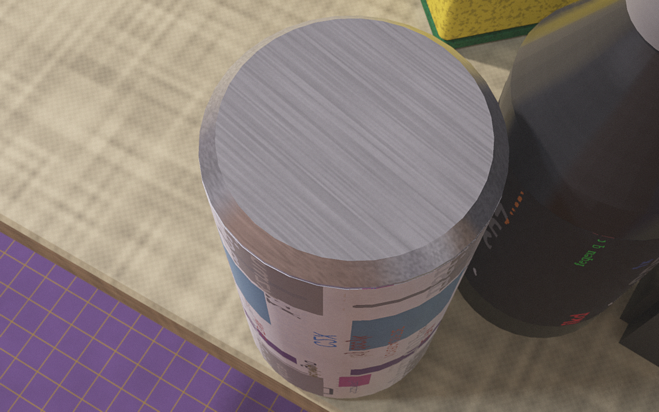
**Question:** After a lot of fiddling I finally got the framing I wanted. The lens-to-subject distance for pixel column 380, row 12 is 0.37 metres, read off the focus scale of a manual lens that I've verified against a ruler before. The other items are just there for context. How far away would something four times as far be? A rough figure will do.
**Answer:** 1.48 metres

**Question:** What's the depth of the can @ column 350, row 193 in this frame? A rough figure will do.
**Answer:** 0.17 metres

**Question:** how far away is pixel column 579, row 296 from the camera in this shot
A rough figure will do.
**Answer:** 0.25 metres

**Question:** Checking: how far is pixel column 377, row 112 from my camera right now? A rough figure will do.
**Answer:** 0.18 metres

